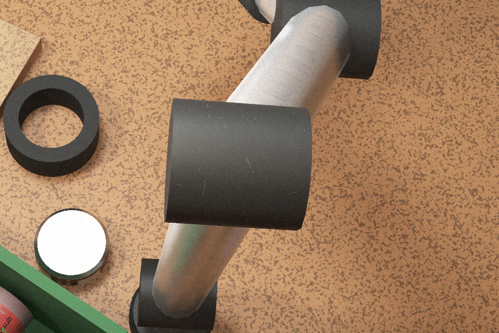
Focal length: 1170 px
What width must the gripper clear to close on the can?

0.08 m

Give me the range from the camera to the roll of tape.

1.4 m

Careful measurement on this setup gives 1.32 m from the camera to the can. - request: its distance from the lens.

1.32 m

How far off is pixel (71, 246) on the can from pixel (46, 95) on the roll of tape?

0.19 m

